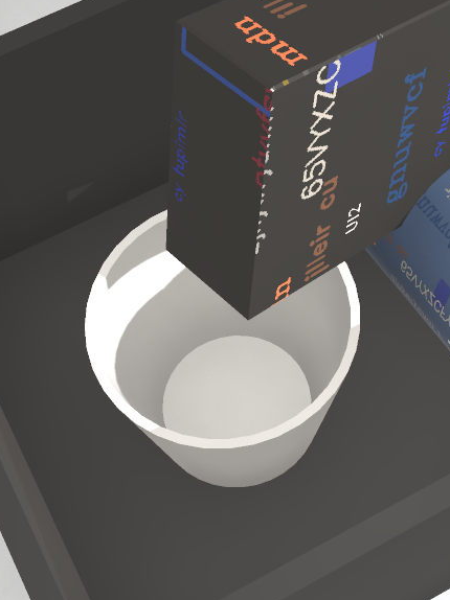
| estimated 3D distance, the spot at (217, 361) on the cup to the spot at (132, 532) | 0.07 m |
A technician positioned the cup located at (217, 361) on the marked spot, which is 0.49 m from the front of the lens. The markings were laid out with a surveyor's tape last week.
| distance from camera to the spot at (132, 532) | 0.47 m |
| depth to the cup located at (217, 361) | 0.49 m |
